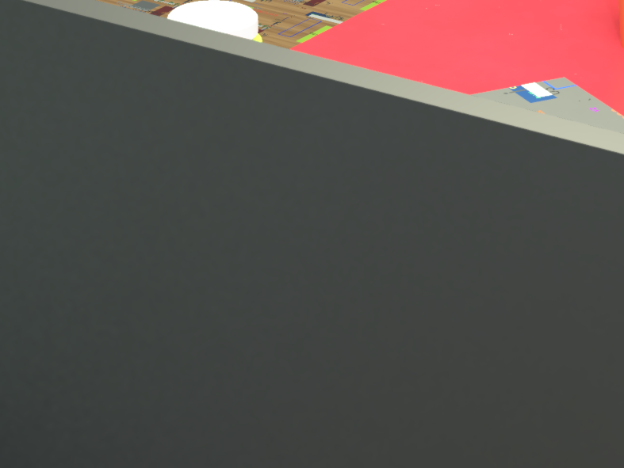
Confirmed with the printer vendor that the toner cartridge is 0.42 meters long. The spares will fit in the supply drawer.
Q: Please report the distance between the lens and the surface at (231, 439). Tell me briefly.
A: That's 1.73 meters.
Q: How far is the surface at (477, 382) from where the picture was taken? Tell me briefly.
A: Looks like 1.63 meters.
